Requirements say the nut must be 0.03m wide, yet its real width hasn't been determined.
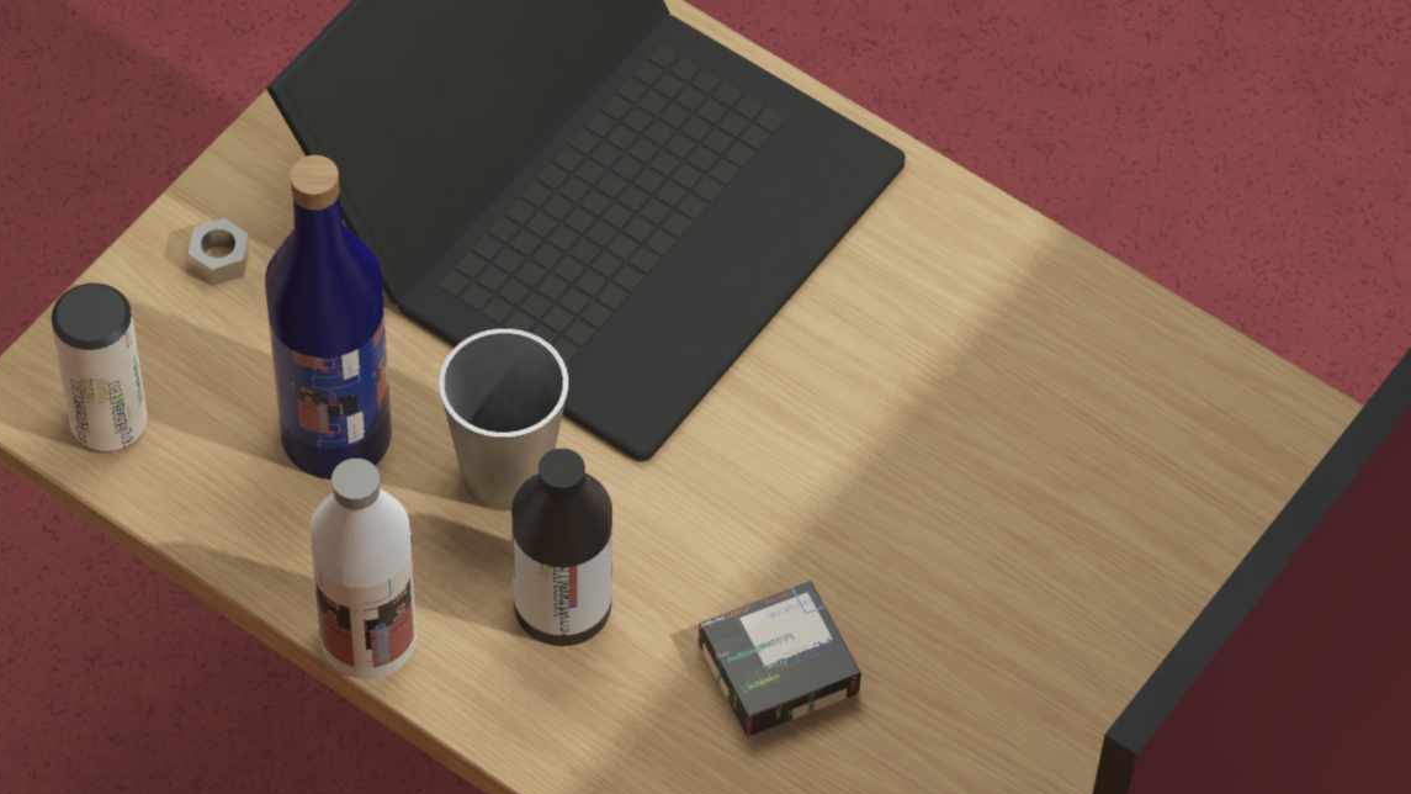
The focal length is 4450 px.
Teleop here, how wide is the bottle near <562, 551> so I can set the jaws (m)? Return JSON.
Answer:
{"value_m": 0.06}
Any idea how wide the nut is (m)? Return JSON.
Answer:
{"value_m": 0.04}
